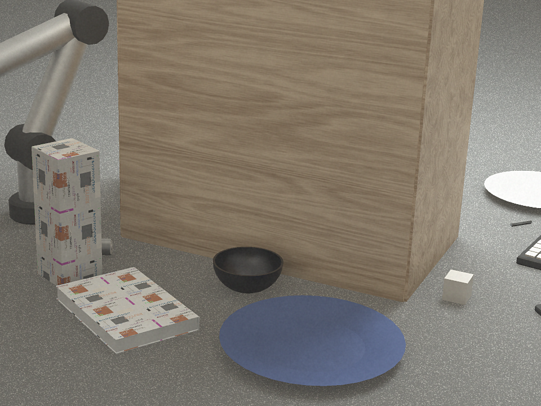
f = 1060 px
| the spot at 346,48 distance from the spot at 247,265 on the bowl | 0.4 m |
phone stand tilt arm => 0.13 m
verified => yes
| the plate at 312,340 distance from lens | 1.4 m |
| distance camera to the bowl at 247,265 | 1.6 m |
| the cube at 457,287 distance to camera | 1.5 m |
